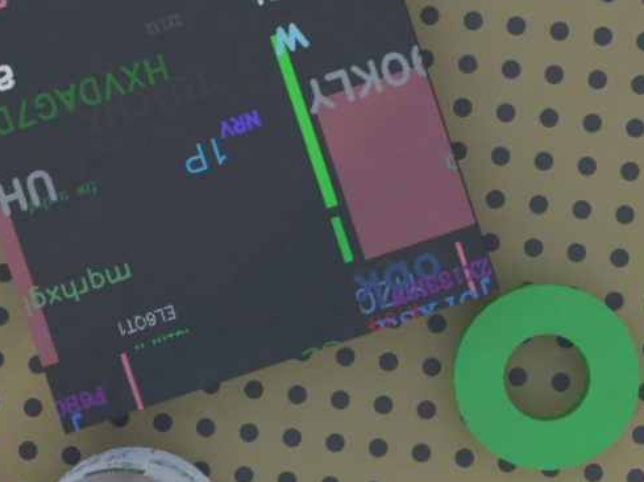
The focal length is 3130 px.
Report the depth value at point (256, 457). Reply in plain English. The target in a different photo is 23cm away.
Roughly 116cm.

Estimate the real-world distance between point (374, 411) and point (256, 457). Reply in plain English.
About 5cm apart.

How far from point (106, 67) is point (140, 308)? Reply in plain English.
Straight line: 9cm.

